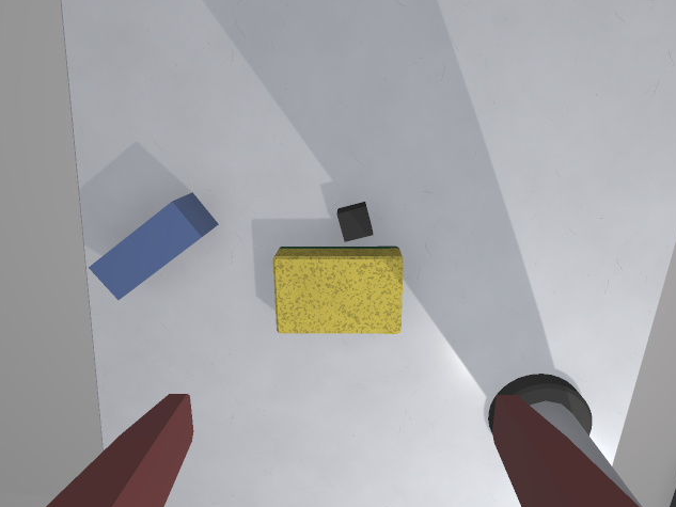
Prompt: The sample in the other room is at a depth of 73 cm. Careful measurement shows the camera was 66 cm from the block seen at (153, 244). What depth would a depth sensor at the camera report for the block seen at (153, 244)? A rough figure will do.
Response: 66 cm.

